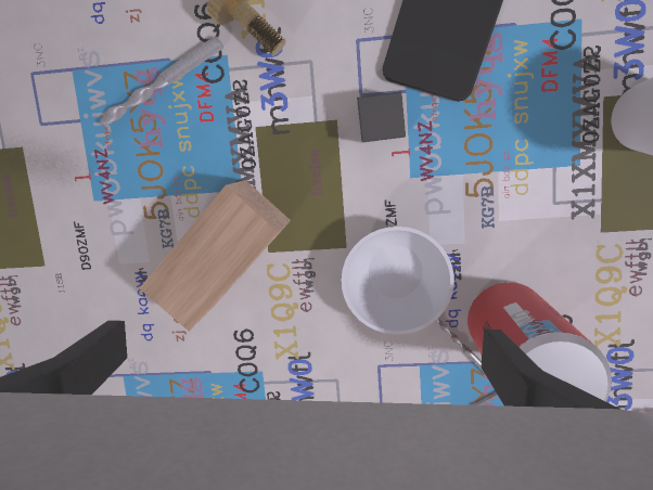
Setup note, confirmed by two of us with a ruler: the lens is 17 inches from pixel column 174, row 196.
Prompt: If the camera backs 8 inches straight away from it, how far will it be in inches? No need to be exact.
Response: 25 inches

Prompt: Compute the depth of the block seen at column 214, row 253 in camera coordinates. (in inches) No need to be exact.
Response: 15 inches

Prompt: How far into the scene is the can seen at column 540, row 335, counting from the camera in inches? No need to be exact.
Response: 12 inches

